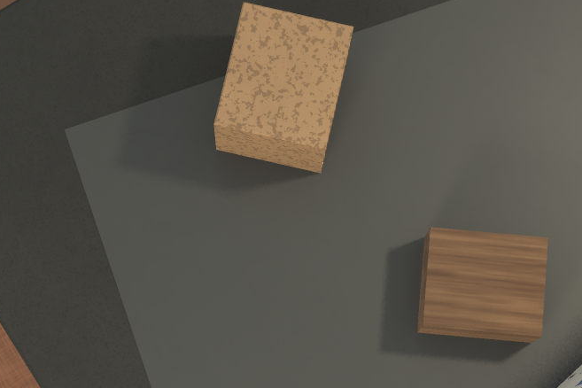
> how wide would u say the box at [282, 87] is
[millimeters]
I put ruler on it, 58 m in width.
About 58 mm, going by the photo. Is 58 m a typo?
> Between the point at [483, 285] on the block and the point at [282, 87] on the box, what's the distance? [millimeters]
Close to 148 mm.
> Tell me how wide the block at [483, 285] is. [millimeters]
Probably around 65 mm.
